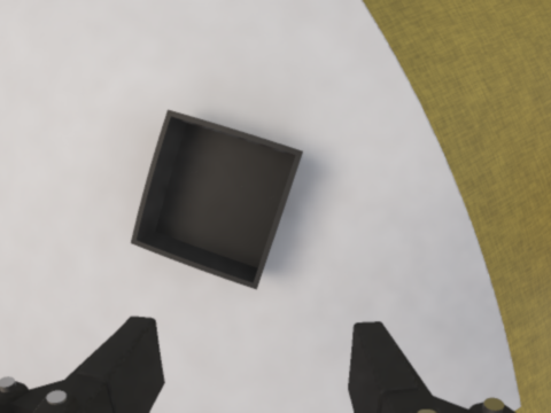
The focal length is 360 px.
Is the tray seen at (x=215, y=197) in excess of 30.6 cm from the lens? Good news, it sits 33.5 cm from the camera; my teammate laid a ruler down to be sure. yes
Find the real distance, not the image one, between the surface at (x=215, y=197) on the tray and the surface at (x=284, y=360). 18.3 cm
